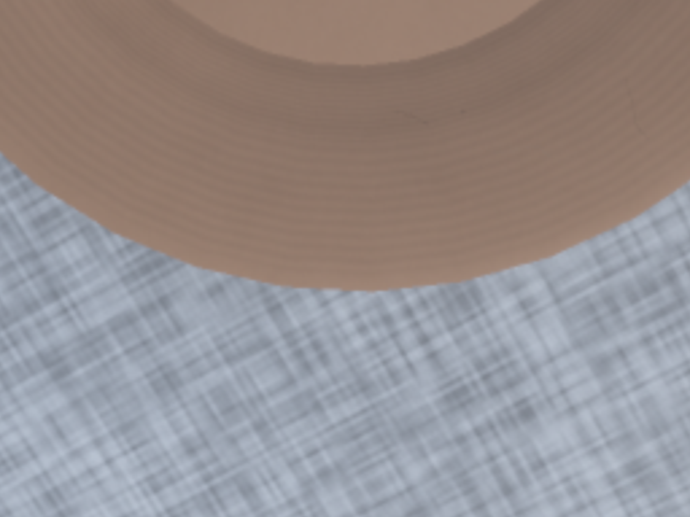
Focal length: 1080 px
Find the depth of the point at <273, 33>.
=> about 20.3 cm
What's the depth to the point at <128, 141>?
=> about 19.7 cm
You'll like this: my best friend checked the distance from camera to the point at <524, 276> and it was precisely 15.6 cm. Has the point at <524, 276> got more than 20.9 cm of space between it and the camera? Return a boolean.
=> false
